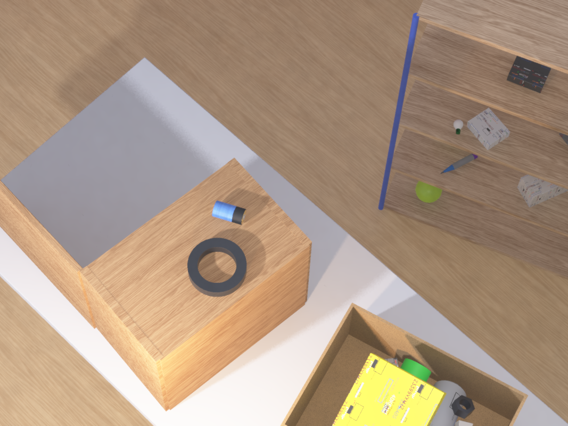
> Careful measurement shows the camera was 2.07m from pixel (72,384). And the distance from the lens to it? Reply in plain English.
That's 2.07m.
